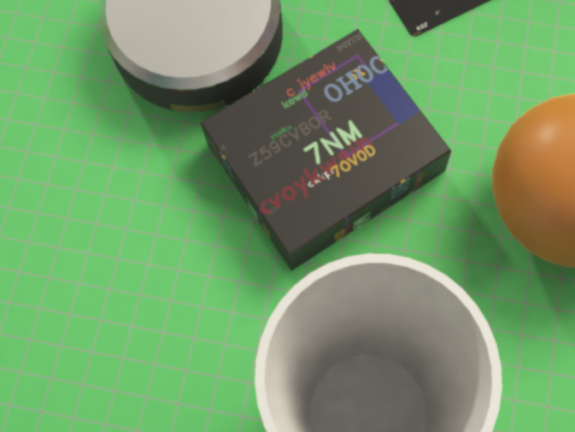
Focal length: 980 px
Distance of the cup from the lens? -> 420 mm.
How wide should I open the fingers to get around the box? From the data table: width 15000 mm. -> I think there's been a mix-up: it looks like 87 mm, not 15000 mm.
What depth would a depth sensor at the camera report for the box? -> 436 mm.
